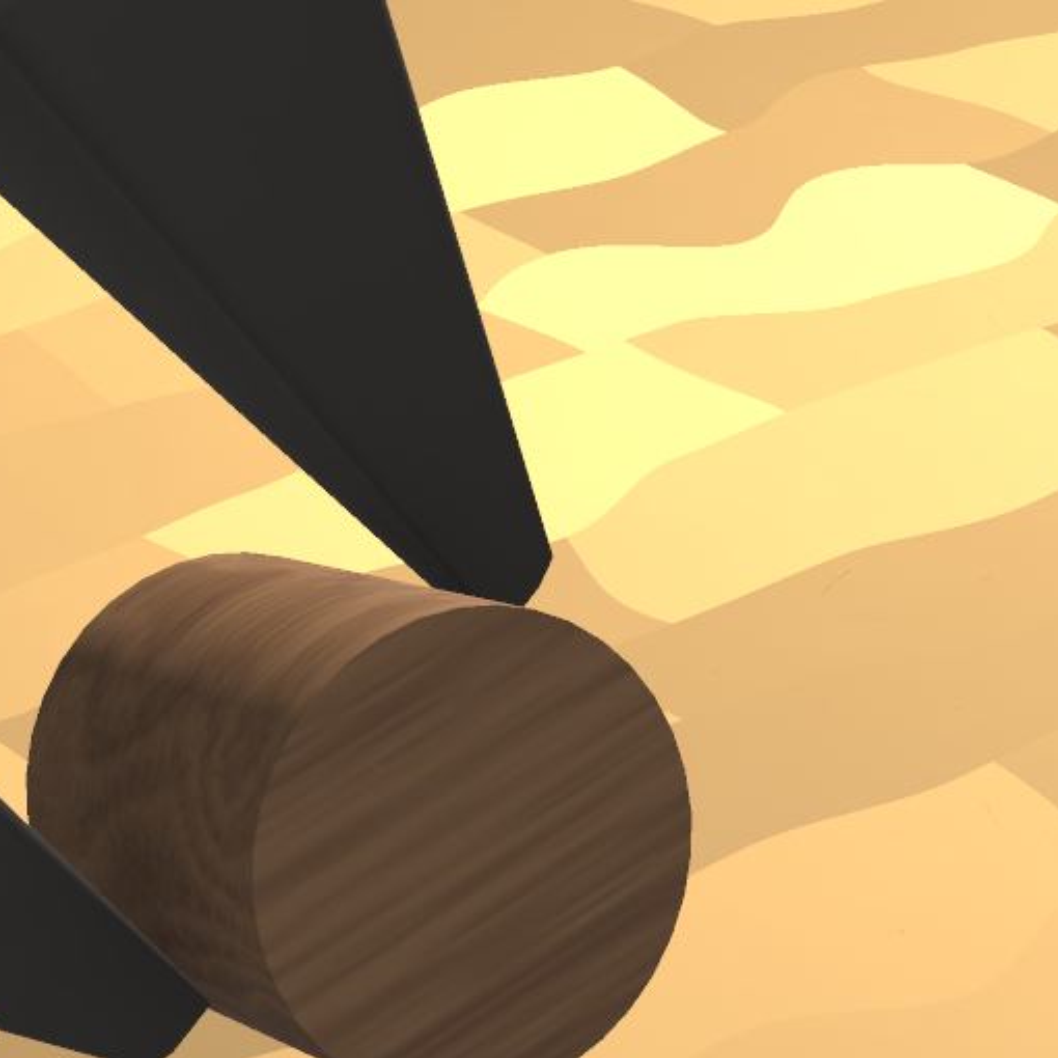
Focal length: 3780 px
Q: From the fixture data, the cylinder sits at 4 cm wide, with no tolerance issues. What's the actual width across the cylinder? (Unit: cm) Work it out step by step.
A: Physical span = 4.0 cm, as given
No estimate is needed, so the answer is 4.0 cm.
